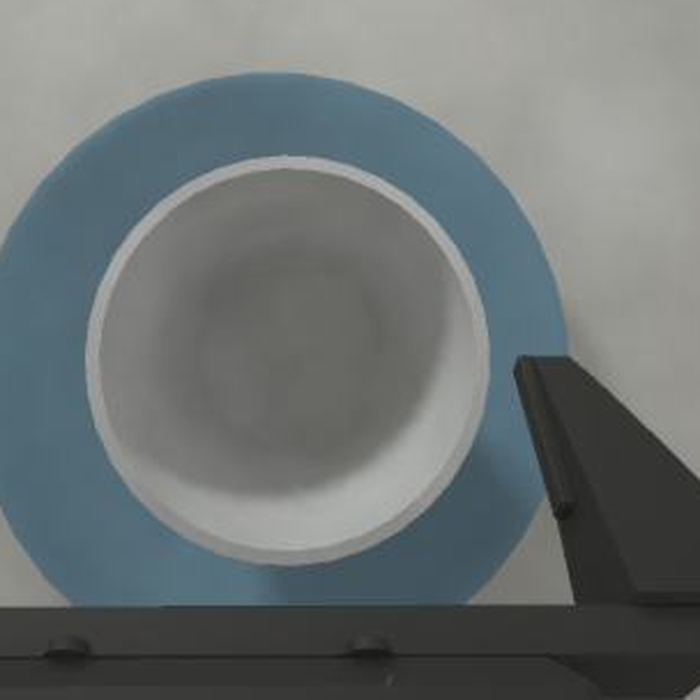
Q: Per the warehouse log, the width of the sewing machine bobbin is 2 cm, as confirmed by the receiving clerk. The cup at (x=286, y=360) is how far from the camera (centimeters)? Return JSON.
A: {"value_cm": 22.9}
